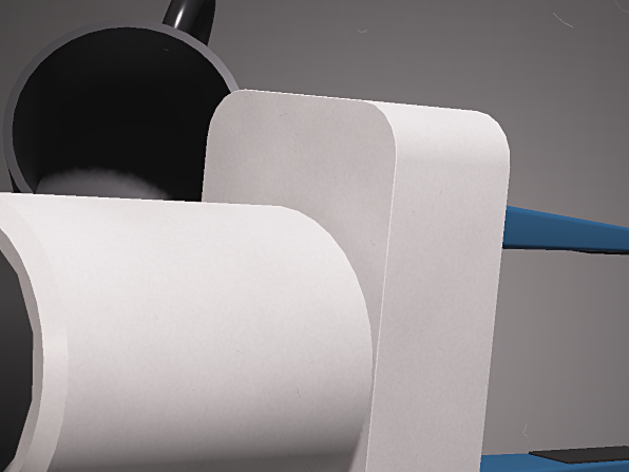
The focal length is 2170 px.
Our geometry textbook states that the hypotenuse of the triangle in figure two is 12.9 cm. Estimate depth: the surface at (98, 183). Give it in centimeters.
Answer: 76.9 centimeters
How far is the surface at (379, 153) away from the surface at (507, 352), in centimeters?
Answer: 34.4 centimeters
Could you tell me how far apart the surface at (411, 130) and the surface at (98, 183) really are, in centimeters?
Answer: 35.8 centimeters
